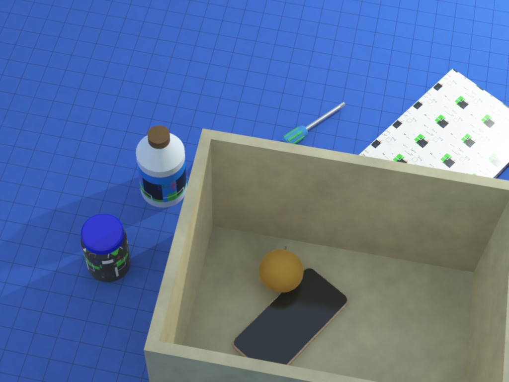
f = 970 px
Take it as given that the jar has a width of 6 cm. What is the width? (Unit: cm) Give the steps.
Actual size = 6.0 cm (given)
So the width is 6.0 cm.
